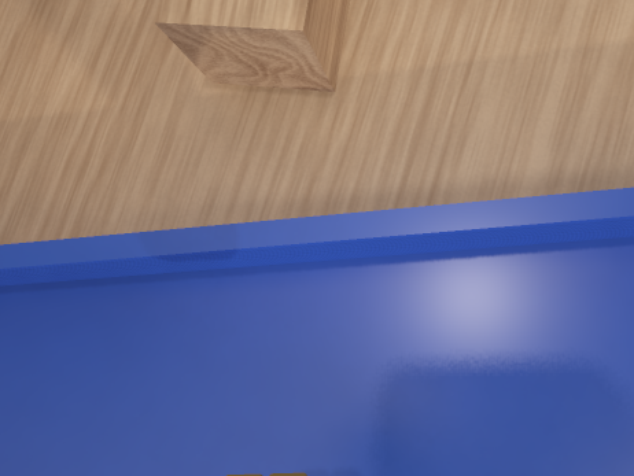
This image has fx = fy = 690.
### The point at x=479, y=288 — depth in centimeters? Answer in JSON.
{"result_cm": 15}

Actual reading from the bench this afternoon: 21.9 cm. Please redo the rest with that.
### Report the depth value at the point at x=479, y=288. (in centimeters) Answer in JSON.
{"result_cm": 21.9}

